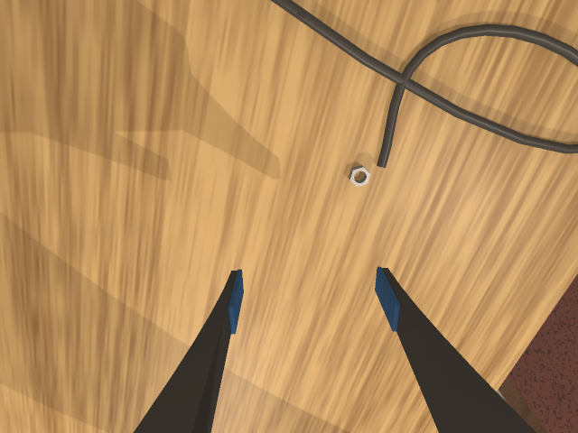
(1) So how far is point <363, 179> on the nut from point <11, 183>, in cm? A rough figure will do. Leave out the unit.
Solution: 26
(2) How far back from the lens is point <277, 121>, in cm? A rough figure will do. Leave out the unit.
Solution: 23
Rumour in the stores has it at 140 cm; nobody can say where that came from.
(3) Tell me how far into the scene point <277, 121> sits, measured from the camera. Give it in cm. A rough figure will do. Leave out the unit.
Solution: 23
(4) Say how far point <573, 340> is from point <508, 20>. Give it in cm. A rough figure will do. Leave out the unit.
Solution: 64
